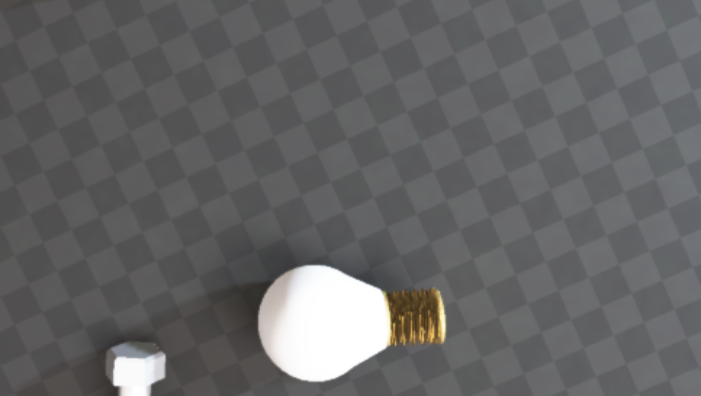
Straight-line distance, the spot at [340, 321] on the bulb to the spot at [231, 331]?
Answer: 2.9 in.
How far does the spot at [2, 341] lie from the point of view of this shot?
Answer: 12.6 in.
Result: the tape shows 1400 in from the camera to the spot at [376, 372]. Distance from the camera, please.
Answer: 1400 in can't be right. It looks like about 13.4 in.
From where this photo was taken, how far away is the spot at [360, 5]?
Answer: 12.4 in.
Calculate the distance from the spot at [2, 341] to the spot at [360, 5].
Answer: 9.7 in.
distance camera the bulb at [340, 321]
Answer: 11.3 in.
